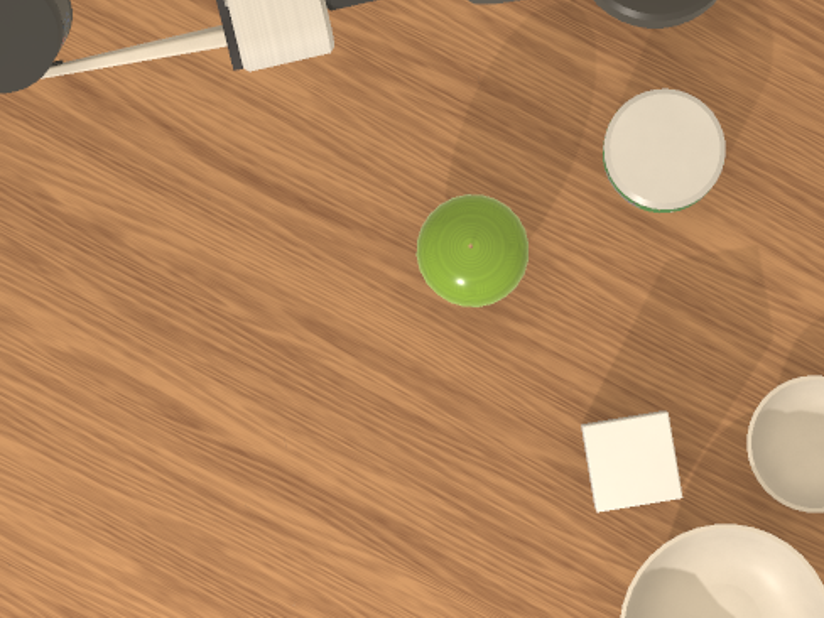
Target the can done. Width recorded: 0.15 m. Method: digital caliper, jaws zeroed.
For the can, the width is 0.15 m.
